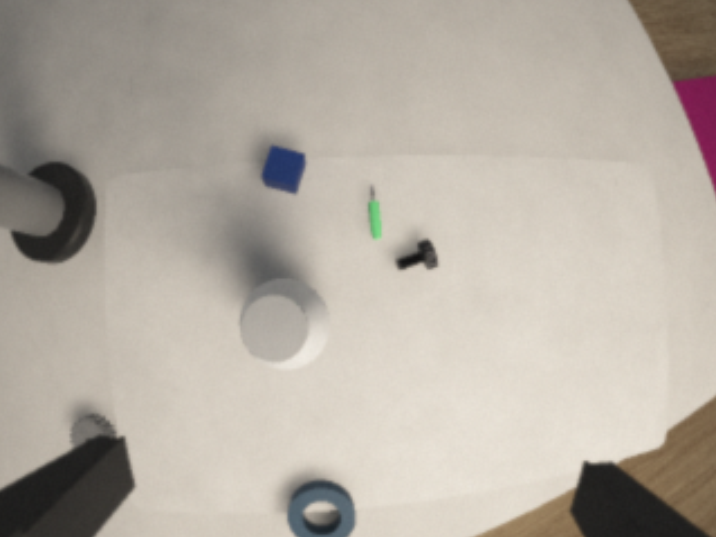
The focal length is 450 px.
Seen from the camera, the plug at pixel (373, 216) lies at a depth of 356 mm.
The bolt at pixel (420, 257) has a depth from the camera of 350 mm.
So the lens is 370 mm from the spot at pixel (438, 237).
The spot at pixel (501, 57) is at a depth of 391 mm.
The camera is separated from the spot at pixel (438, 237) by 370 mm.
